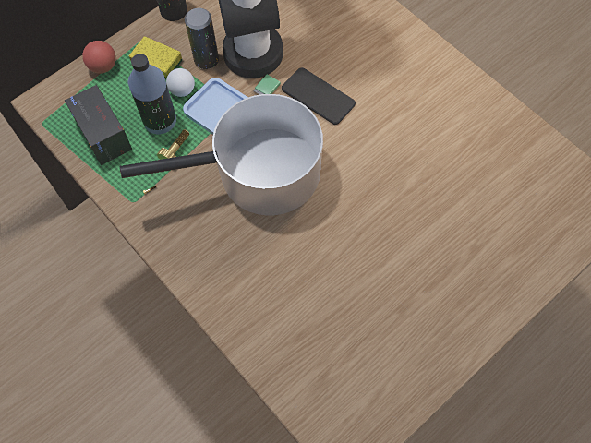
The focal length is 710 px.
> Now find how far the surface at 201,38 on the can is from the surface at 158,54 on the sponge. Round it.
0.13 m.
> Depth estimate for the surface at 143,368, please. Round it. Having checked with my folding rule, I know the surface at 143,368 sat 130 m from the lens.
I think there's been a mix-up: it looks like 2.11 m, not 130 m.
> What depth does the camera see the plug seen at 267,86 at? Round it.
1.45 m.
